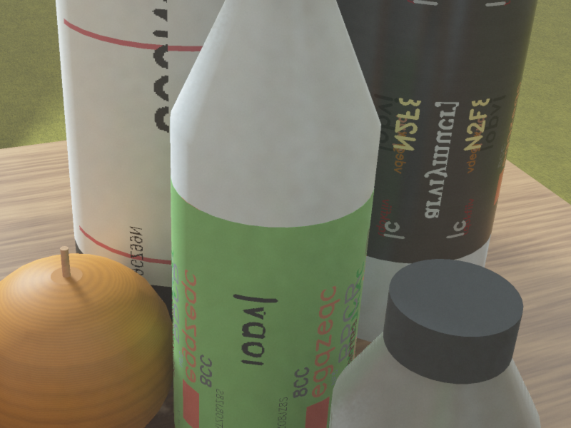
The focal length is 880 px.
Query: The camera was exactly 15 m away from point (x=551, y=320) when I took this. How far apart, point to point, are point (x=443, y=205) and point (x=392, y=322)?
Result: 5.4 in
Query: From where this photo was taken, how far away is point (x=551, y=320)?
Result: That 15 m doesn't fit this picture. I'd estimate 14.9 in.
